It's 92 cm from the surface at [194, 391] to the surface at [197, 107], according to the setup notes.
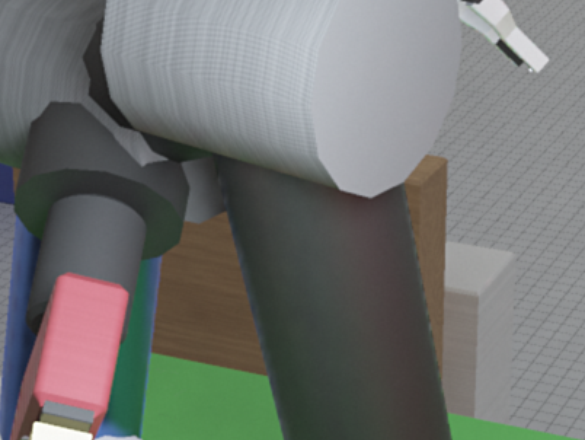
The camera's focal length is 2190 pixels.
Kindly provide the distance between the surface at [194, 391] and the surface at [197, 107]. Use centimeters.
92 centimetres
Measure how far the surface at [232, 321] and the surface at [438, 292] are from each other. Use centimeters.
about 28.7 centimetres
